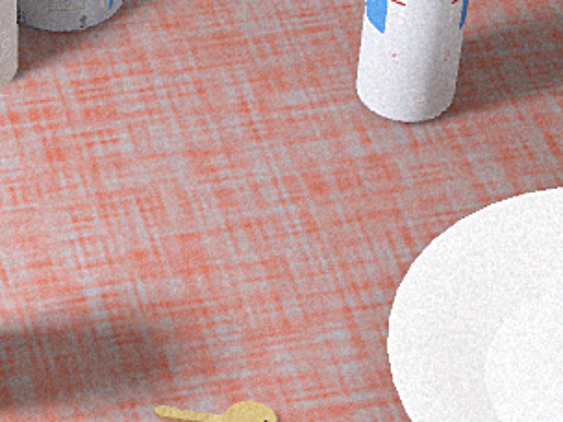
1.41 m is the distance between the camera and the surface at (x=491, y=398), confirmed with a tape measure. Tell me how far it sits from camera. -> 1.41 m
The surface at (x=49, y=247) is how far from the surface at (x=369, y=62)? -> 0.23 m
